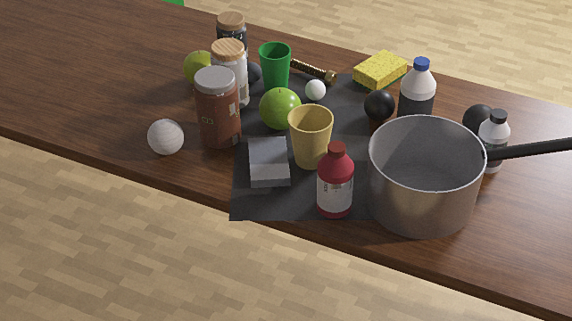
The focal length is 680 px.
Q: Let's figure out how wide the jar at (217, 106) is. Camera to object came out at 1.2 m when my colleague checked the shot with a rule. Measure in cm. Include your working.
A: Distance from the camera ≈ 120.0 cm (from the question)
Endpoints: (196, 109), (238, 104)
Apparent size = √((238 - 196)² + (109 - 104)²) = 42 px
True size = distance from the camera · apparent size / focal length = 120.0 · 42 / 680 = 7.4 cm
